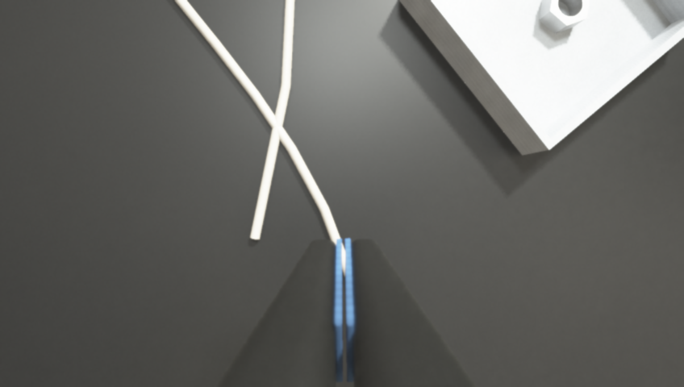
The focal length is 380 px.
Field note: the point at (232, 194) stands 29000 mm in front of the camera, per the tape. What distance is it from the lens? It looks closer to 160 mm, so I'd double-check that 29000 mm.
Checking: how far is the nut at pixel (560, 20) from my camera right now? 157 mm
